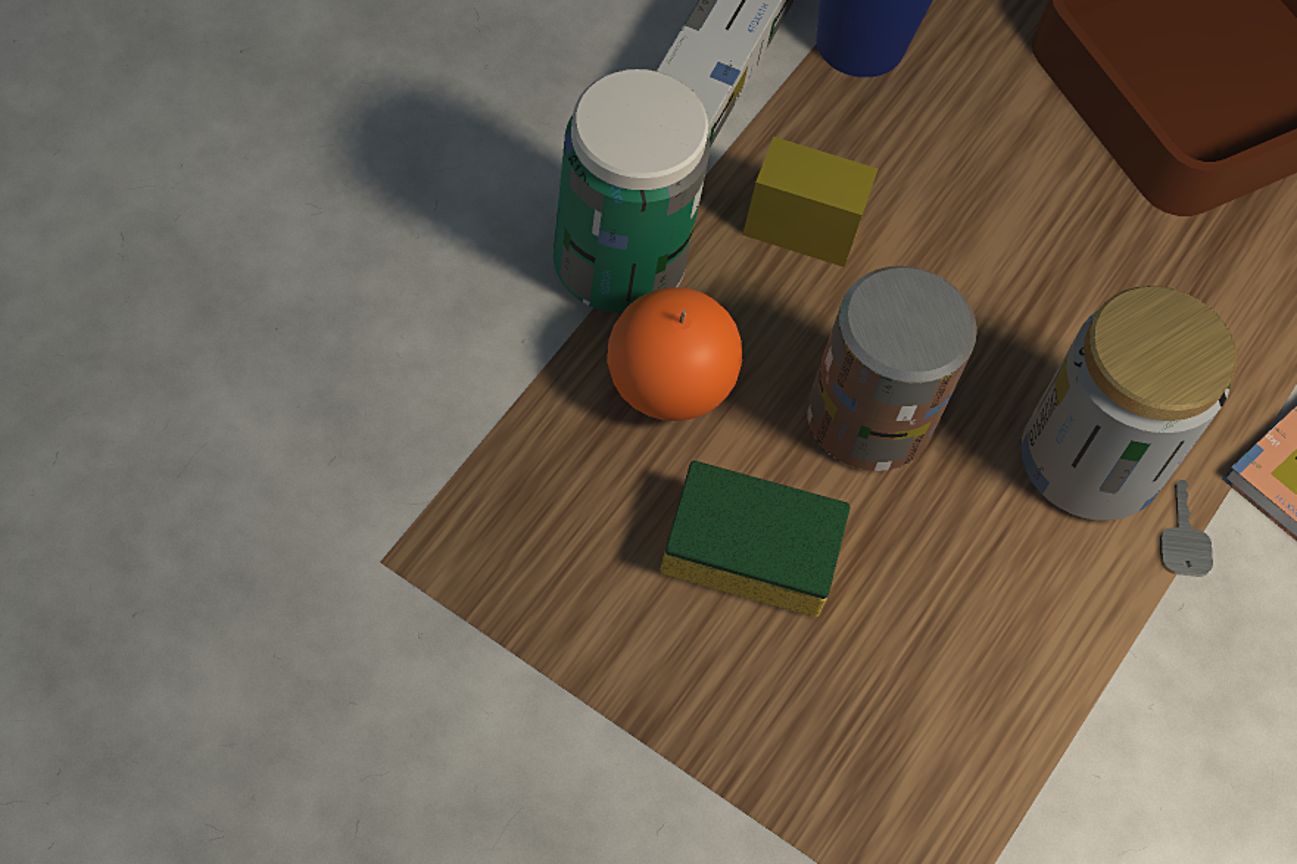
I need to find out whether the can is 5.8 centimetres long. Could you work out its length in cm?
12.3 centimetres or so.

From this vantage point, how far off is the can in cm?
Looks like 103.4 centimetres.

